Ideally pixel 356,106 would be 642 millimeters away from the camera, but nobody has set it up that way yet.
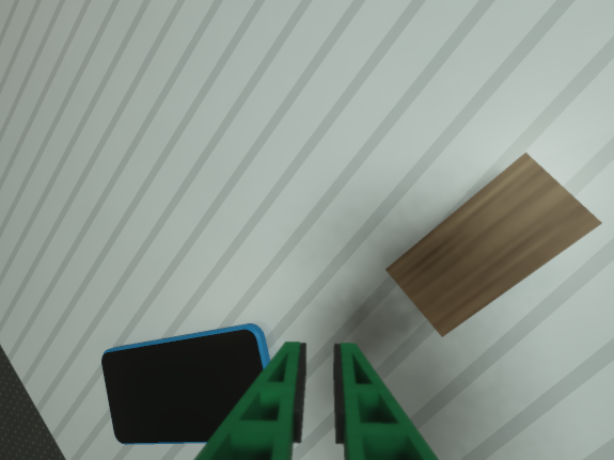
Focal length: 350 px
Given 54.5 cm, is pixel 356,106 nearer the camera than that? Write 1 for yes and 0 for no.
1
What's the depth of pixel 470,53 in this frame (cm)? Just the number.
17.3
